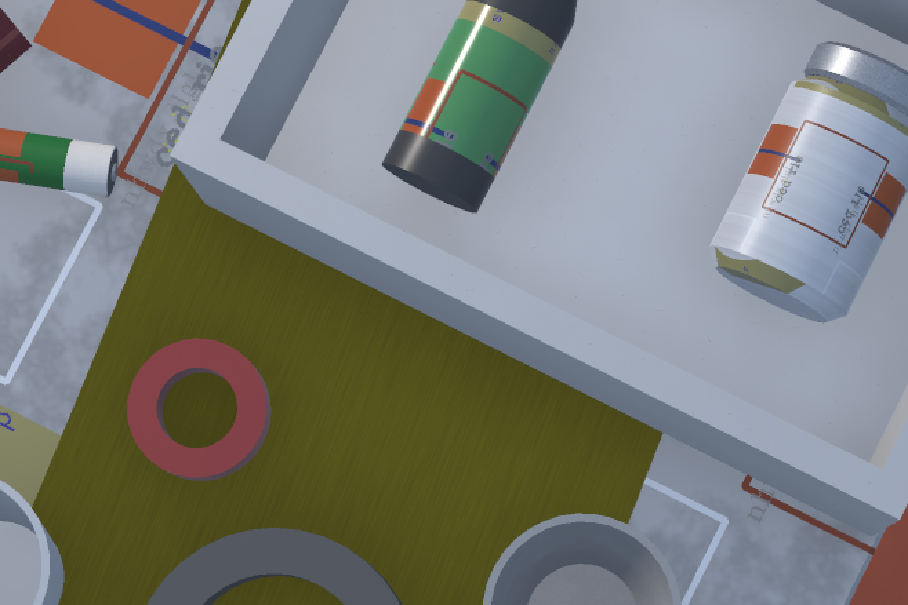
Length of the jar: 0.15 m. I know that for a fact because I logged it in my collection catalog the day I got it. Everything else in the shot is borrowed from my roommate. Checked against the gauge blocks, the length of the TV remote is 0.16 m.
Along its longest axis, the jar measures 0.15 m.
